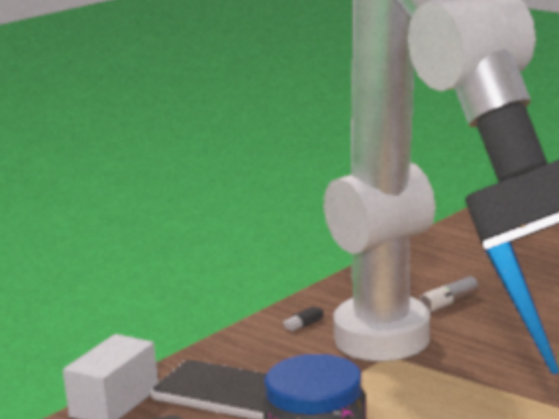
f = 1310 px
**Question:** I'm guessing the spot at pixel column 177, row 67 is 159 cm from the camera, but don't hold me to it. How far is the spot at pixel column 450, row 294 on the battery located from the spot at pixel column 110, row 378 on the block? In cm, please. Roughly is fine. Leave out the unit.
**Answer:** 40

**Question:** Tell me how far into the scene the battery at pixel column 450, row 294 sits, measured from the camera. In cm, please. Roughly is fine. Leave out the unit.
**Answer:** 141

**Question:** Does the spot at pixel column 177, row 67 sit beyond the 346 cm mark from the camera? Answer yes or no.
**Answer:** yes

